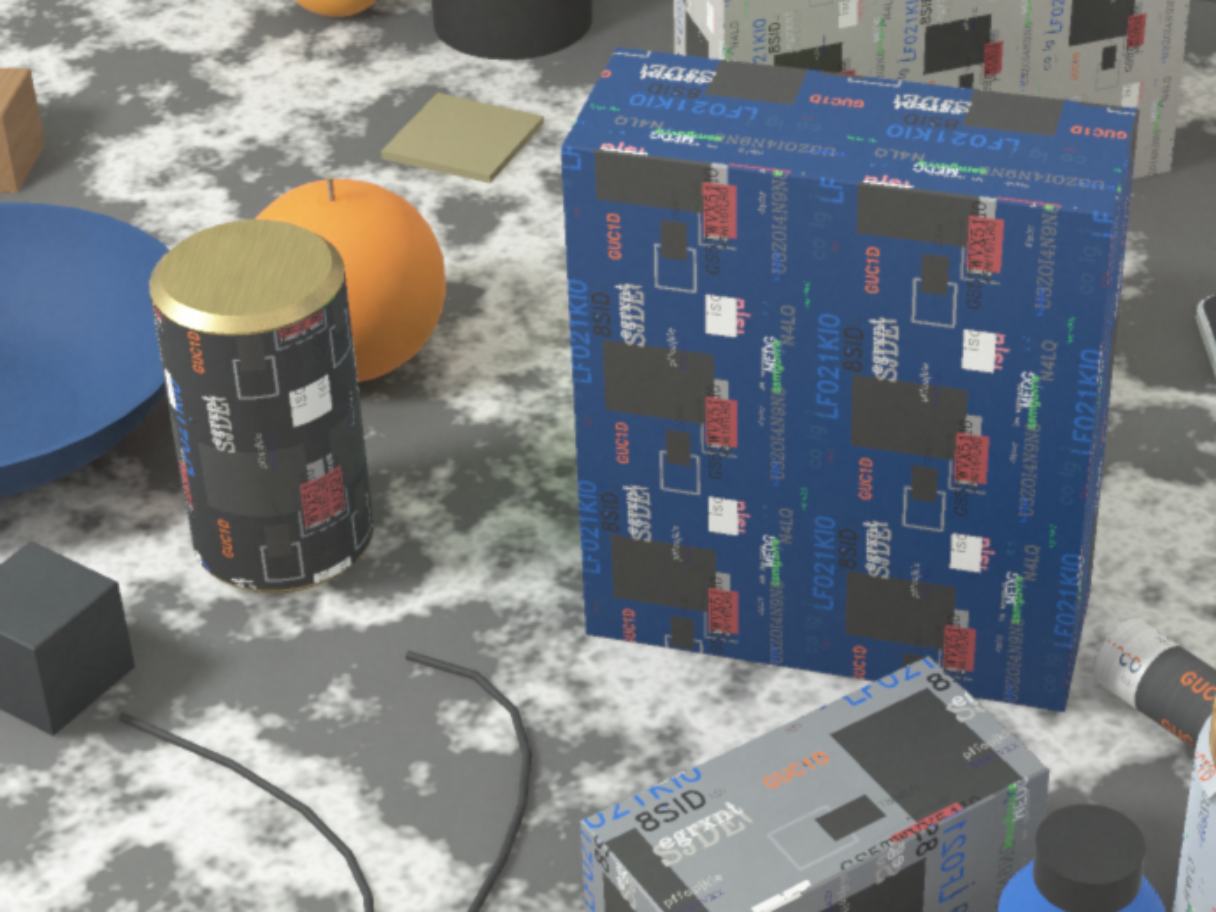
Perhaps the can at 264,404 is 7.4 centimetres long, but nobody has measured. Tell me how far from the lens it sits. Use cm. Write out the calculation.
Physical size ≈ 13.3 cm
Edges: (237, 222), (299, 590)
Size in the image = √((299 − 237)² + (590 − 222)²) = 373 px
Focal length ≈ 2720 px
Depth = focal length × physical size / size in the image = 2720 × 13.3 / 373 = 97.0 cm
